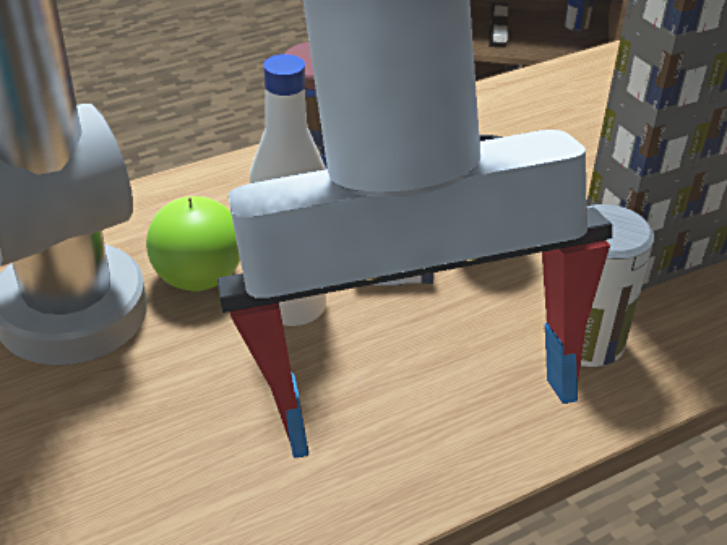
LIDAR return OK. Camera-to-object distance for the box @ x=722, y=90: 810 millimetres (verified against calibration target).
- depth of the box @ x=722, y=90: 810 millimetres.
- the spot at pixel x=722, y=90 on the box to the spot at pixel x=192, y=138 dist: 2181 millimetres.
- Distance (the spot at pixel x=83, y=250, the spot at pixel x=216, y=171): 274 millimetres.
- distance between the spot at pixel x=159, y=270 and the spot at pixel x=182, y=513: 237 millimetres.
